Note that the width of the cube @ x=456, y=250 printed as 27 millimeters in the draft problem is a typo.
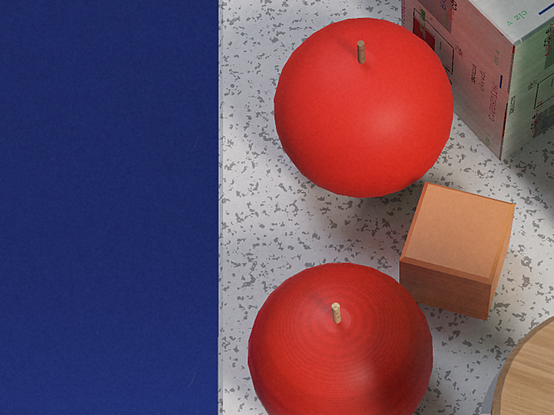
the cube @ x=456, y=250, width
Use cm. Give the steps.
Depth: about 47.7 cm
Opposite edges: (407, 237), (502, 262)
Apparent size = sqrt((502 - 407)^2 + (262 - 237)^2) = 98 px
Focal length: about 1390 px
Real size = depth * apparent size / focal length = 47.7 * 98 / 1390 = 3.4 cm
